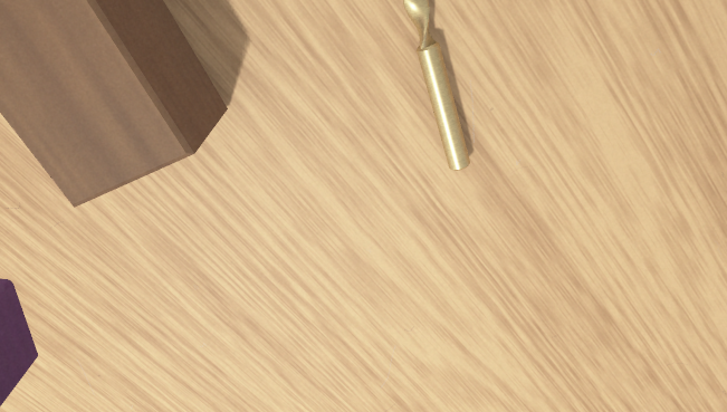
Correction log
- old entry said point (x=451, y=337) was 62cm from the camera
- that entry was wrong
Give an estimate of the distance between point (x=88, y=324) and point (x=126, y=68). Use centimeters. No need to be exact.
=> approx 13cm
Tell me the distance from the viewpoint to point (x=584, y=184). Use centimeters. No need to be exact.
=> Roughly 20cm.
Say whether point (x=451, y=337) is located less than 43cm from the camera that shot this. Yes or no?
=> yes
